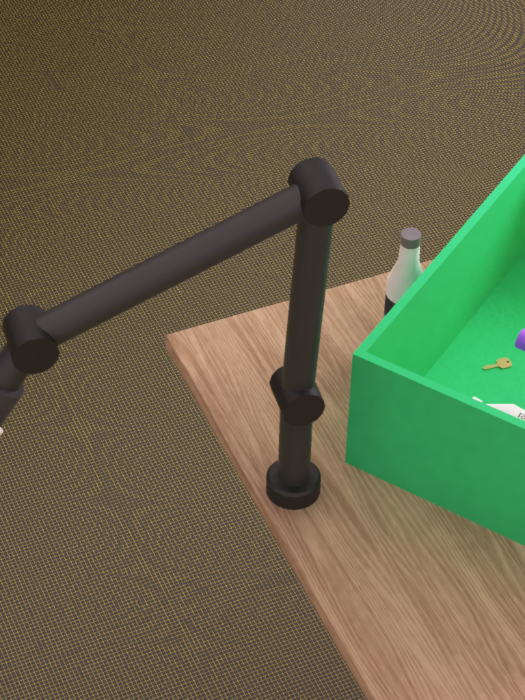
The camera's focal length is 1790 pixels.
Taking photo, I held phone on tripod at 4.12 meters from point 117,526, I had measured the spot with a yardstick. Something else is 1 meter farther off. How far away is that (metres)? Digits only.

5.12

